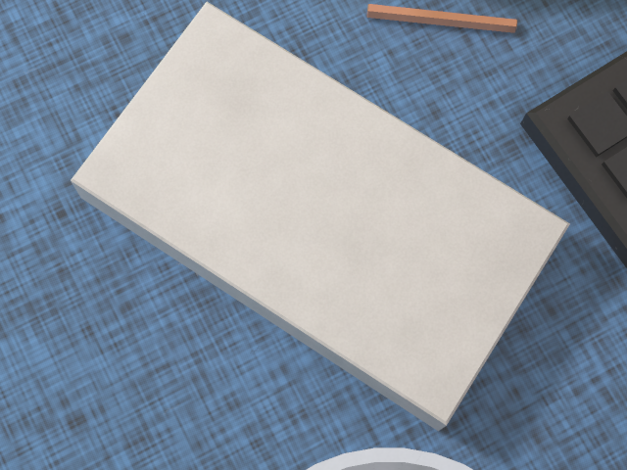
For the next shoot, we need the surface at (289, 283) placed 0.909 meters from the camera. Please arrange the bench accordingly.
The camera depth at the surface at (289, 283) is 0.333 meters.
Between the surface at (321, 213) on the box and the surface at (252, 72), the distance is 0.053 meters.
